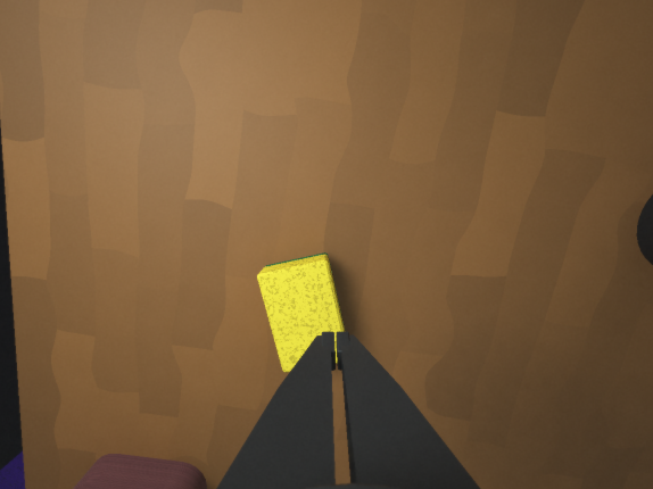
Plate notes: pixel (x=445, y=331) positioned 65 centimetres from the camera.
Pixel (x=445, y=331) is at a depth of 65 centimetres.
